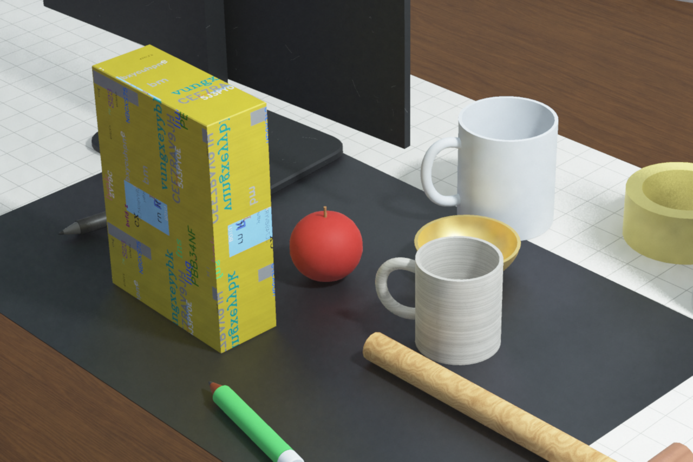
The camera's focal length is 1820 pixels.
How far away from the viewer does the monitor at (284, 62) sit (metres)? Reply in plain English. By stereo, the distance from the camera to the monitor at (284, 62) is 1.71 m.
Using the given value, 1.71 m.
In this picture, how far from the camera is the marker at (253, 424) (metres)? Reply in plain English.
1.41 m.
